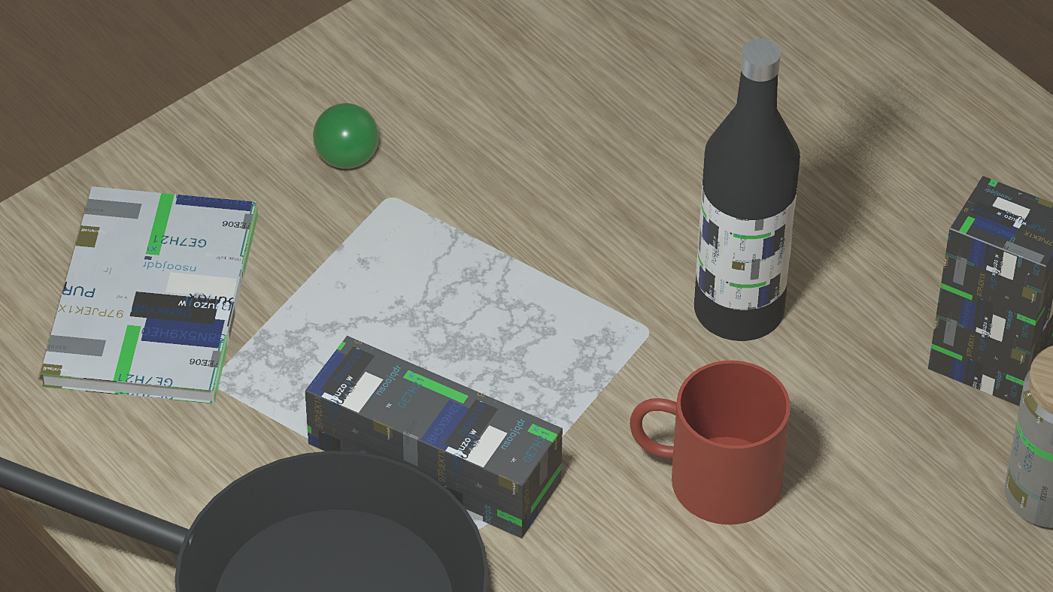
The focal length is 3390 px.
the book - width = 0.15 metres
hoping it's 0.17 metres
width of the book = 0.15 metres
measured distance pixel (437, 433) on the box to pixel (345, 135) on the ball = 0.35 metres
